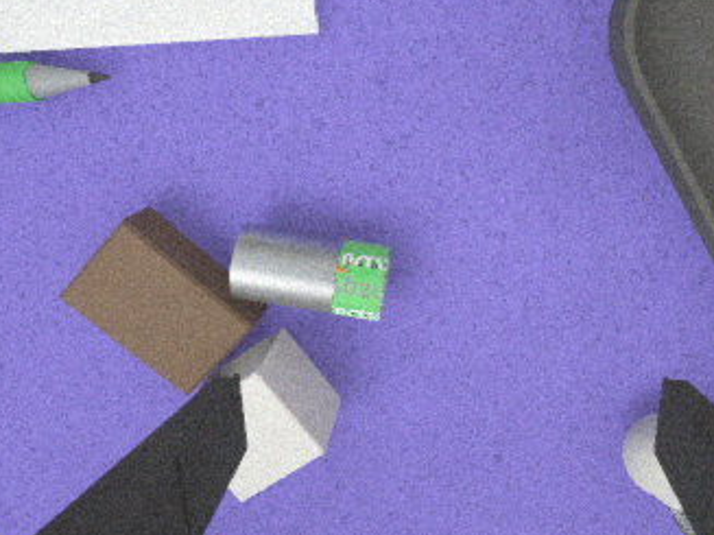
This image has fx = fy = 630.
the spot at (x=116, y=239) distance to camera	0.217 meters
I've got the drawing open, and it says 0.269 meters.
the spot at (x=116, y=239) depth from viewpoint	0.269 meters
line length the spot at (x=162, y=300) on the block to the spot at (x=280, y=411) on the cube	0.068 meters
